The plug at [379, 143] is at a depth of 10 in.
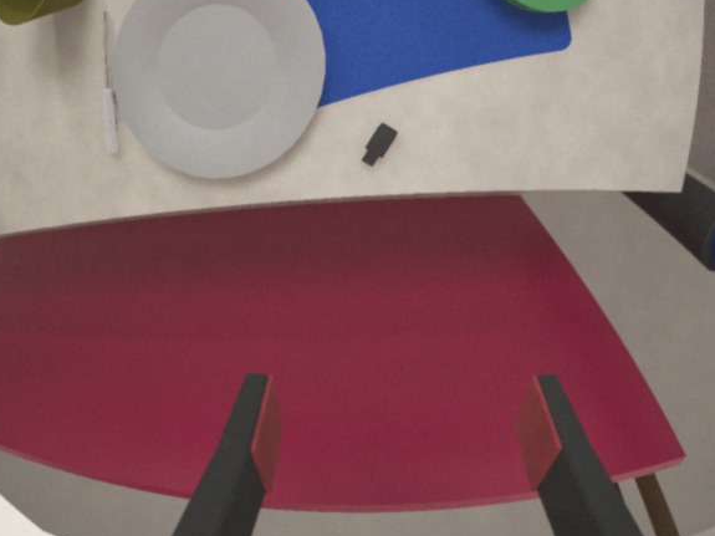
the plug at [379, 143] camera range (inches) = 10
